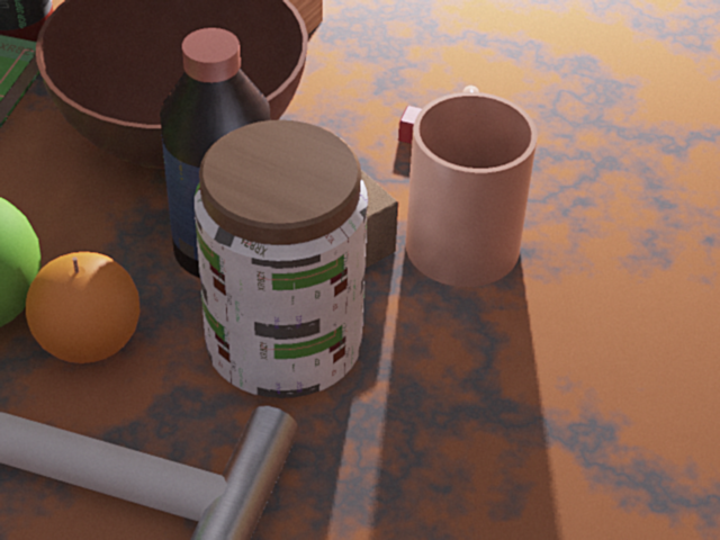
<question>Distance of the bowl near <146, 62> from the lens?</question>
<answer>93.9 centimeters</answer>
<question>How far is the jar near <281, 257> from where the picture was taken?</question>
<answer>67.6 centimeters</answer>
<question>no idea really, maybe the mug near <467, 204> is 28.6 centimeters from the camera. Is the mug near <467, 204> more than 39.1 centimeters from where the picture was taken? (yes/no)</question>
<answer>Yes</answer>
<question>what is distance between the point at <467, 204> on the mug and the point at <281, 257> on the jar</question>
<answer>14.2 centimeters</answer>
